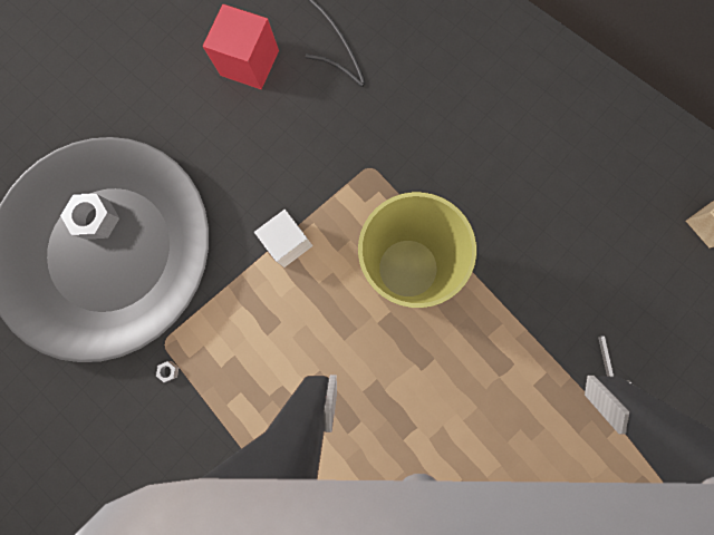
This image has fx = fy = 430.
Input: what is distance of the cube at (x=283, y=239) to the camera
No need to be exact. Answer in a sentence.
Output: The z-distance from the camera to the cube at (x=283, y=239) is 38 cm.
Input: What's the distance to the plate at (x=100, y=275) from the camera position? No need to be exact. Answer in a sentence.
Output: Seen from the camera, the plate at (x=100, y=275) lies at a depth of 41 cm.
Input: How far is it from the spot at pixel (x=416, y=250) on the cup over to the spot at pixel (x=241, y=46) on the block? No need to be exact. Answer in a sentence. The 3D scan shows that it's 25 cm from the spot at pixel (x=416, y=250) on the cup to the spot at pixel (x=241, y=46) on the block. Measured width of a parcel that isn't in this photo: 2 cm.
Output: Going straight from the spot at pixel (x=416, y=250) on the cup to the spot at pixel (x=241, y=46) on the block covers 25 cm.
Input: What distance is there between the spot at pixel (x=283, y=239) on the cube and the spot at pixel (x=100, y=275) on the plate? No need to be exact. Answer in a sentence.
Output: The distance from the spot at pixel (x=283, y=239) on the cube to the spot at pixel (x=100, y=275) on the plate is 19 cm.
